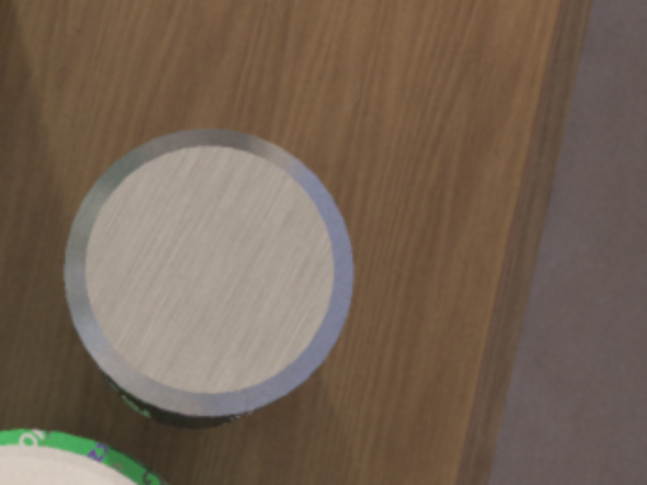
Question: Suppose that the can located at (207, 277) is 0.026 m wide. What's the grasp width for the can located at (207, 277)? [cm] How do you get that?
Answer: True size ≈ 2.6 cm (given)
Answer: 2.6 cm
